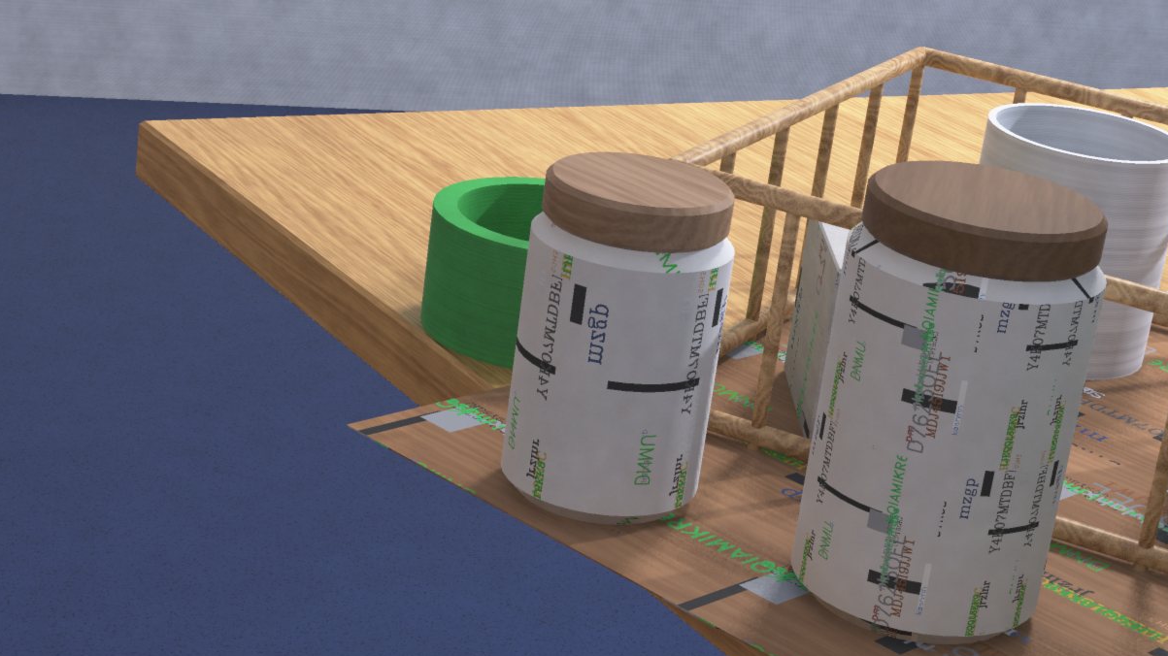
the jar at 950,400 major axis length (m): 0.149
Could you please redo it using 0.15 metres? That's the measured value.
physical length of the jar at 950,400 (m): 0.15
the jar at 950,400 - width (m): 0.078
